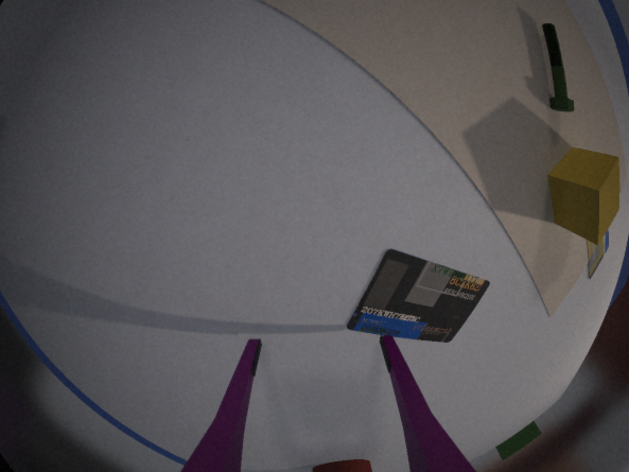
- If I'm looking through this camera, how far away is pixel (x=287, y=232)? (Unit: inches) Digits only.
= 4.3
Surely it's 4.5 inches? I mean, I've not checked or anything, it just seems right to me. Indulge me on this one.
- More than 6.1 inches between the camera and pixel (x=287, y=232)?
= No.
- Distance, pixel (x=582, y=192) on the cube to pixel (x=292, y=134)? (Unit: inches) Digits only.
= 6.6
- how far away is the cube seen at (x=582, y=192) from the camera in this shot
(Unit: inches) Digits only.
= 3.1
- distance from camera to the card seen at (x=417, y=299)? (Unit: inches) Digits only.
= 5.1
